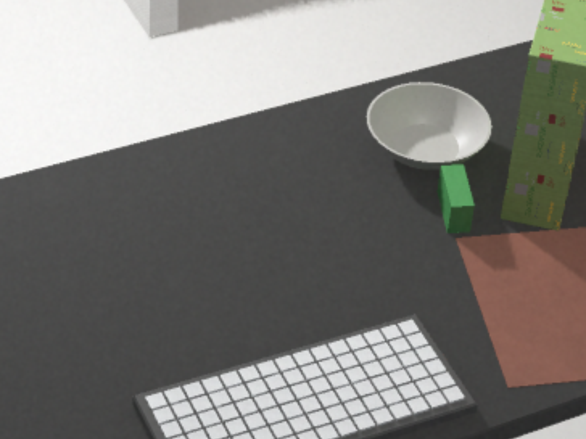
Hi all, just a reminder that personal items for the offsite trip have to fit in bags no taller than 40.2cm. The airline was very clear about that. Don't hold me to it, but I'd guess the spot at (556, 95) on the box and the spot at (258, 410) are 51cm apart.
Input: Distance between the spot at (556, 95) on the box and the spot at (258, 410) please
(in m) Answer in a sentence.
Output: Measured point to point, the spot at (556, 95) on the box and the spot at (258, 410) are 0.44 m apart.
